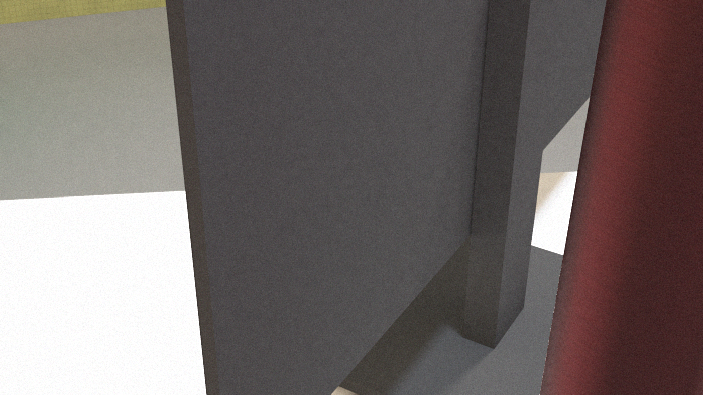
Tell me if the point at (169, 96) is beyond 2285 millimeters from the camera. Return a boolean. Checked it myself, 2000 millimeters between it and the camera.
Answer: False
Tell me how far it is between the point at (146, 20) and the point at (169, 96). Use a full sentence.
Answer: The vector from the point at (146, 20) to the point at (169, 96) has a length of 407 millimeters.
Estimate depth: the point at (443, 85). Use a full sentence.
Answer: The camera sees the point at (443, 85) at a depth of 415 millimeters.
